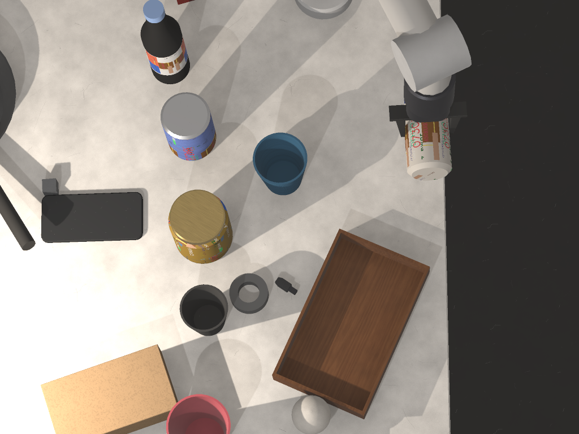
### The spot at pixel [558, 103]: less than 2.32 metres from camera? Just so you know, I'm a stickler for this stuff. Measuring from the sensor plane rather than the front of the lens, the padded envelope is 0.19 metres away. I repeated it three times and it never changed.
no

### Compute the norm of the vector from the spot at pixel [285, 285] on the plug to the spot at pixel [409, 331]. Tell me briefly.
Roughly 0.2 metres in a straight line.

